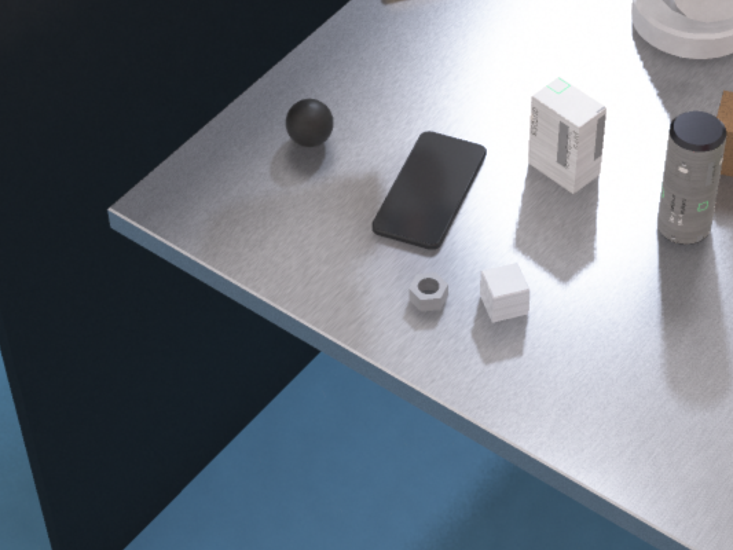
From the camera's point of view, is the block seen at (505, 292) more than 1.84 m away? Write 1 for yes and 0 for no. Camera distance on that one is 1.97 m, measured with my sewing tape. 1
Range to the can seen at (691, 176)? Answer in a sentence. The depth is 1.98 m.
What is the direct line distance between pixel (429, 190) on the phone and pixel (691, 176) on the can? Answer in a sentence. It comes to 0.29 m.
